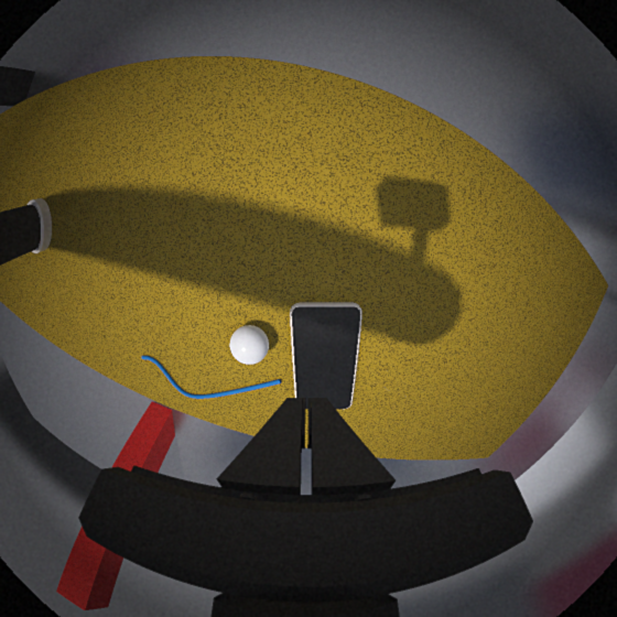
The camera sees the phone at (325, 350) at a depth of 0.277 meters.
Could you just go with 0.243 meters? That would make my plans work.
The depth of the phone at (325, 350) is 0.277 meters.
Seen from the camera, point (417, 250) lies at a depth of 0.233 meters.
